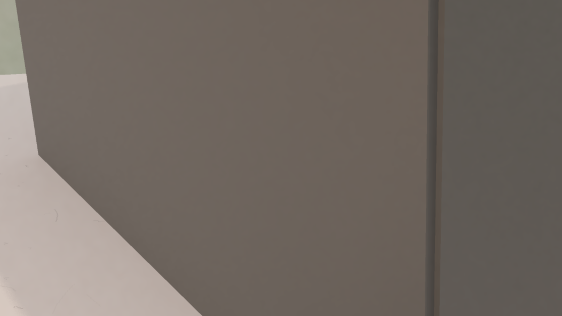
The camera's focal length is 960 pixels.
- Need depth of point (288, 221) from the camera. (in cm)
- around 36.2 centimeters
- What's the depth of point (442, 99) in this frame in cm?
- around 26.9 centimeters
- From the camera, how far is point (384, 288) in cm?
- around 31.1 centimeters
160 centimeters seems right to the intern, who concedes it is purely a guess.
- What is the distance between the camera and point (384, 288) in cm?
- around 31.1 centimeters
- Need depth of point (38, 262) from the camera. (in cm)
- around 53 centimeters
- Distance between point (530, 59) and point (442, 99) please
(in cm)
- around 3.2 centimeters
